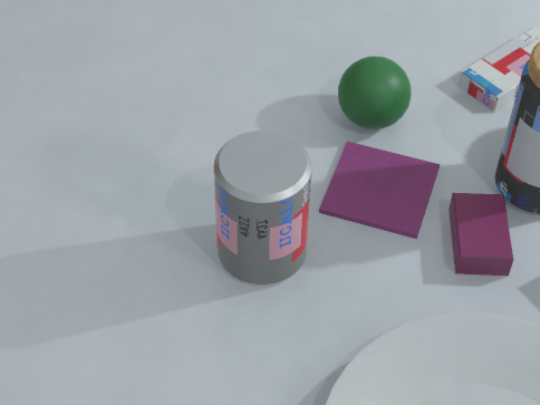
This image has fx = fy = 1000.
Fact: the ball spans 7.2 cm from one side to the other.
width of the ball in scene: 7.2 cm
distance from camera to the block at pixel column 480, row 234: 91 cm
